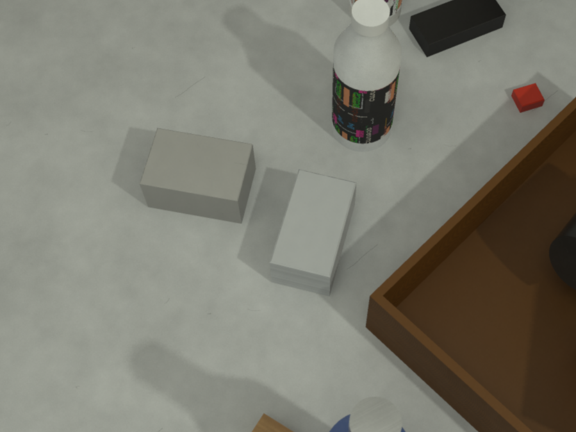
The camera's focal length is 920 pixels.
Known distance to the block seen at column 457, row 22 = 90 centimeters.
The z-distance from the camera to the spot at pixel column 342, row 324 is 79 centimeters.
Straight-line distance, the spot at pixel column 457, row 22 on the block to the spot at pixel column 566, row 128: 16.1 centimeters.
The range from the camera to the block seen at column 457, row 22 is 90 centimeters.
